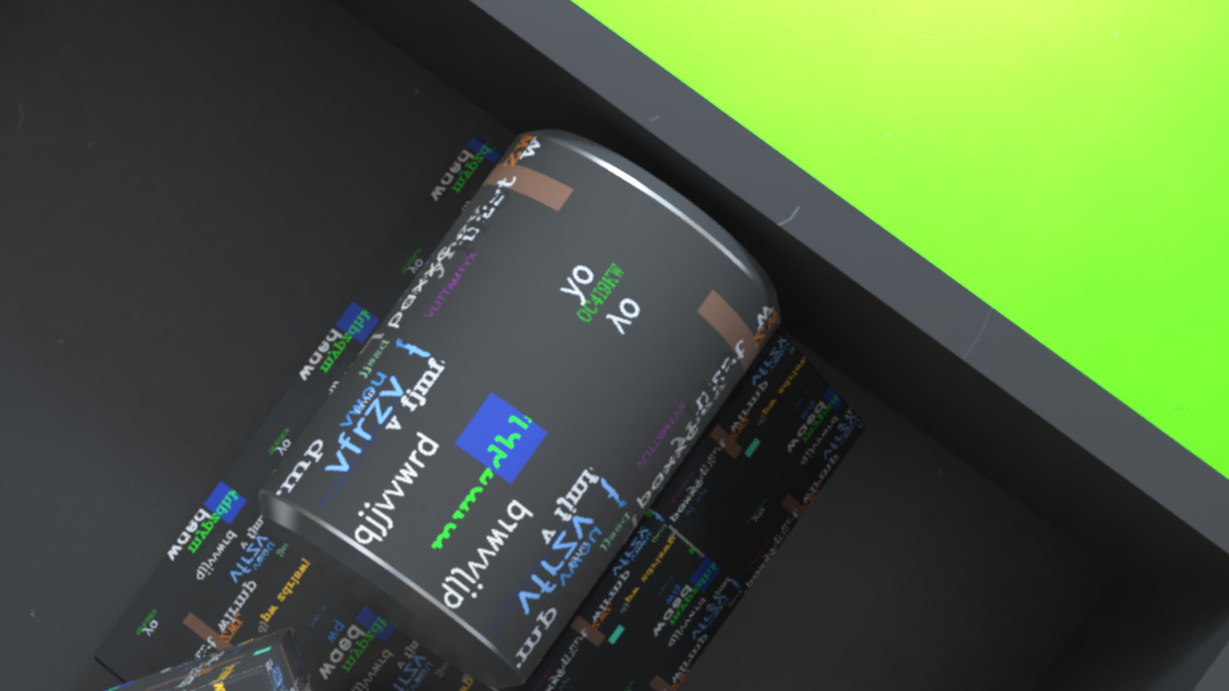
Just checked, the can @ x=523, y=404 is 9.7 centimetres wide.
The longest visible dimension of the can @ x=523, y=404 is 15.6 centimetres.
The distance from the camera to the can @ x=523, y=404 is 103.2 centimetres.
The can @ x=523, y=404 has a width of 9.7 centimetres.
